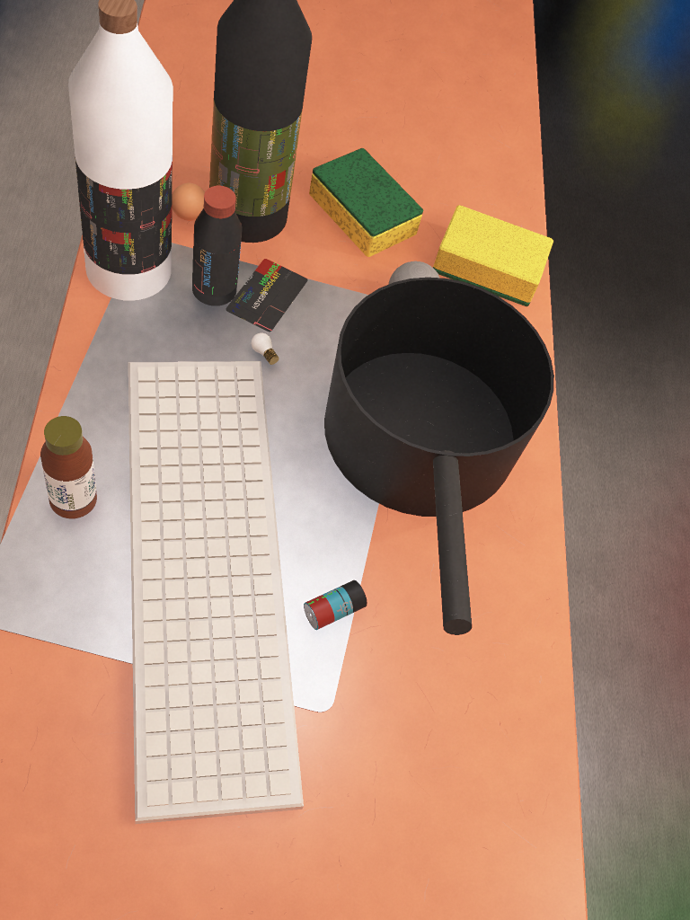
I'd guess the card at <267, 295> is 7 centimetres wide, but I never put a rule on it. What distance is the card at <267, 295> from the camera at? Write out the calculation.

Physical size ≈ 5.5 cm
Endpoints: (247, 280), (287, 309)
Apparent size = sqrt((287 - 247)^2 + (309 - 280)^2) = 49 px
Focal length ≈ 1040 px
Depth = focal length * physical size / apparent size = 1040 * 5.5 / 49 = 116.7 cm
